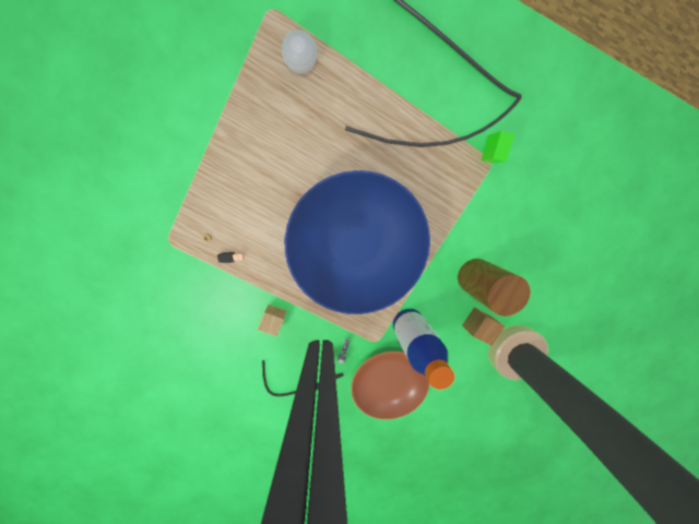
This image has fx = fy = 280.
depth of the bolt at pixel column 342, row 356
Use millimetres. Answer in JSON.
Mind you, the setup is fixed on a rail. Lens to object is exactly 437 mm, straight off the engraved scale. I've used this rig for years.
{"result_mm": 437}
